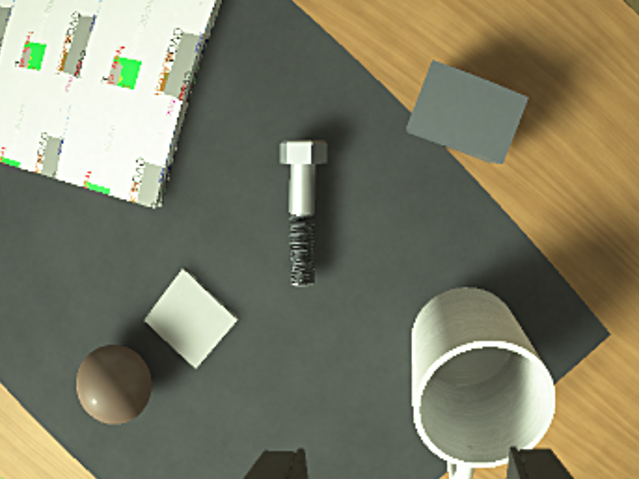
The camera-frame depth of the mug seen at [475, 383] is 12.9 in.
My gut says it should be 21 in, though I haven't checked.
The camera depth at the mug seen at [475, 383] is 12.9 in.
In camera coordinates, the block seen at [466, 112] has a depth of 10.1 in.
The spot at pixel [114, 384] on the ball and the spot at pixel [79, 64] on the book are 8.7 in apart.
